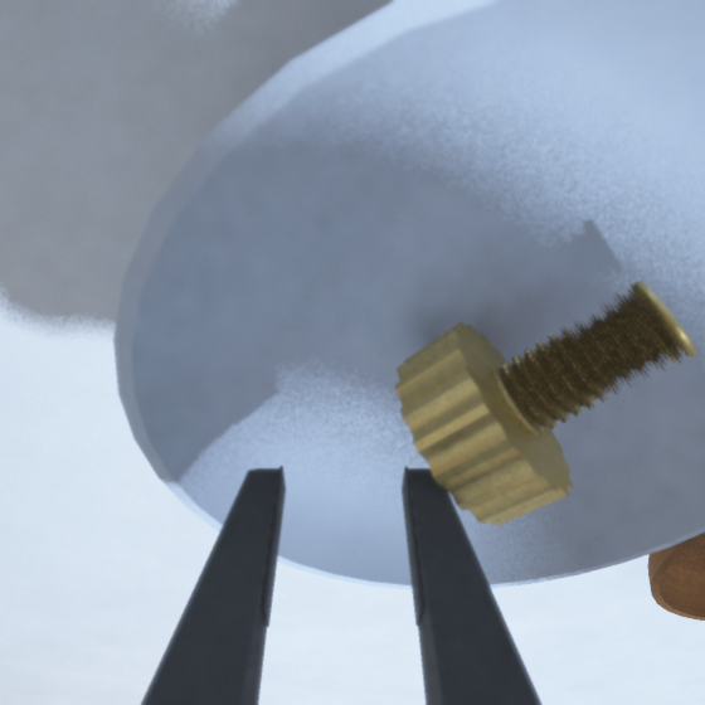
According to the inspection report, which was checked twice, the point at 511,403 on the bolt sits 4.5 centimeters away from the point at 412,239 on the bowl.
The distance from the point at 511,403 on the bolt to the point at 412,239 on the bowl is 4.5 centimeters.
